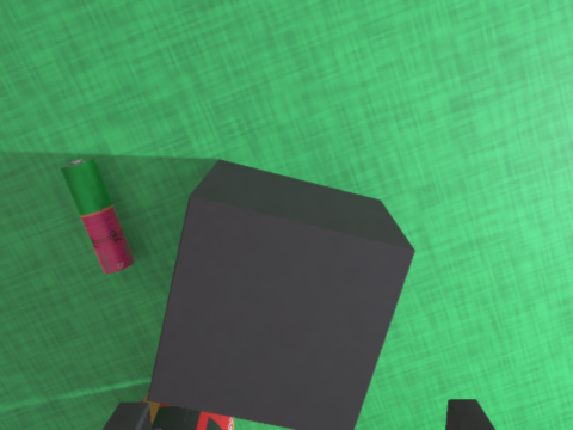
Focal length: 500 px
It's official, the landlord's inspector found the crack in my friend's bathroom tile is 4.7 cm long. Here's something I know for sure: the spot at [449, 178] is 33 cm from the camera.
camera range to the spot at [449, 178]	33 cm
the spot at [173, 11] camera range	30 cm
